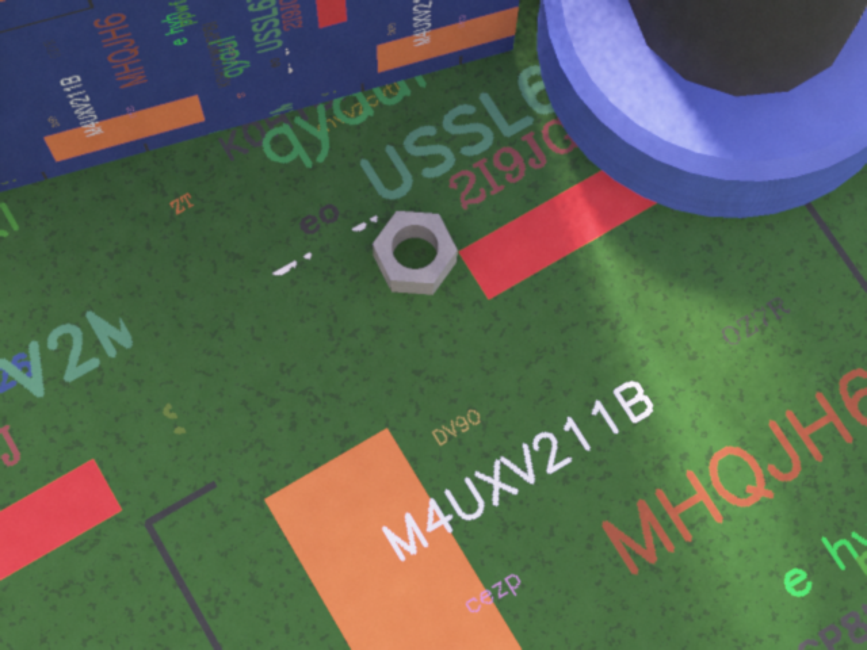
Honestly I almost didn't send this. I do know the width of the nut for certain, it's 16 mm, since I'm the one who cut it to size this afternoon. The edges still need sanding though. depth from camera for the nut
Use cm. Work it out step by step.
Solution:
Physical size = 1.6 cm (from the question)
Edges: (372, 249), (455, 255)
Size in the image = √((455 − 372)² + (255 − 249)²) = 83 px
Focal length ≈ 1740 px
Distance from the camera = focal length × physical size ÷ size in the image = 1740 × 1.6 ÷ 83 = 33.5 cm
